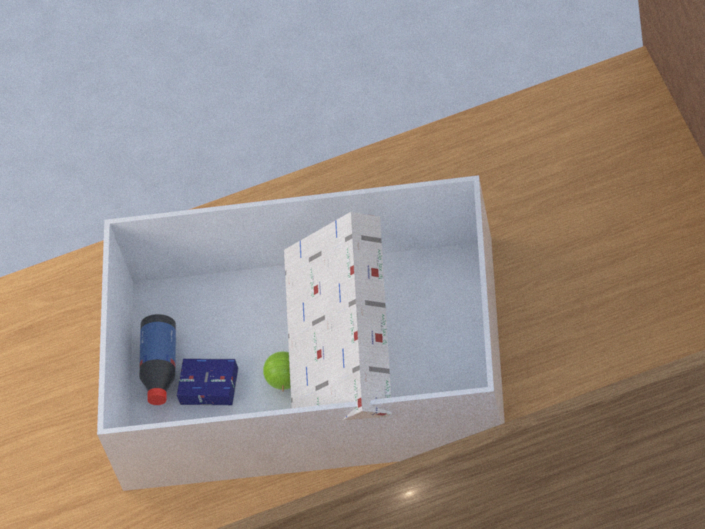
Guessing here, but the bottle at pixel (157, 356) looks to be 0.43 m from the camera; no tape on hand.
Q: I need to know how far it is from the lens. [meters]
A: I'd estimate 4.12 m.
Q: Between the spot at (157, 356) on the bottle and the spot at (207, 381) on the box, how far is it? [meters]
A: approx 0.09 m
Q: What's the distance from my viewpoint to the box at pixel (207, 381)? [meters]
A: Approximately 4.11 m.
